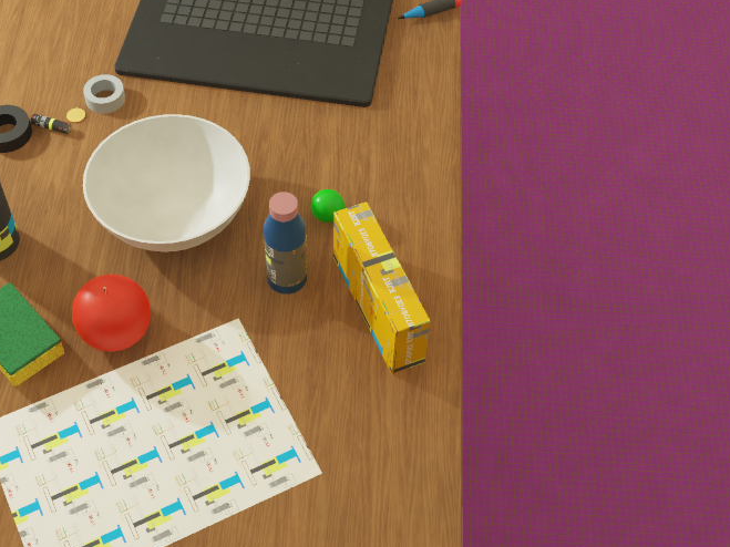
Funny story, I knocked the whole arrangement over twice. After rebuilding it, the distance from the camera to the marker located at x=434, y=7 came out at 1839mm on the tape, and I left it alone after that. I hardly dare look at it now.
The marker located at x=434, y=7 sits 1839mm from the camera.
